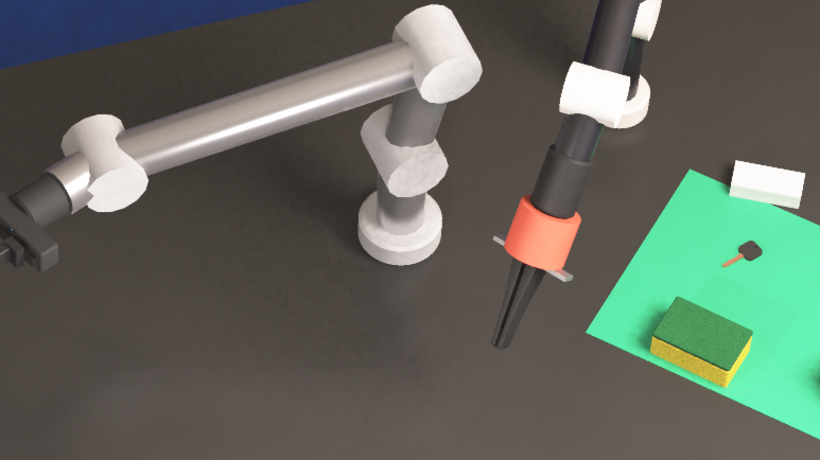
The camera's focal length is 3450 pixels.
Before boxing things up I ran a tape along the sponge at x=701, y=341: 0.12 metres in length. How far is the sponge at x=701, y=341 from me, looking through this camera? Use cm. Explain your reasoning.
Physical span ≈ 12.0 cm, as given
Edges: (660, 322), (742, 361)
Span in the image = √((742 − 660)² + (361 − 322)²) = 91 px
Distance from the camera = focal length × physical span ÷ span in the image = 3450 × 12.0 ÷ 91 = 454.9 cm
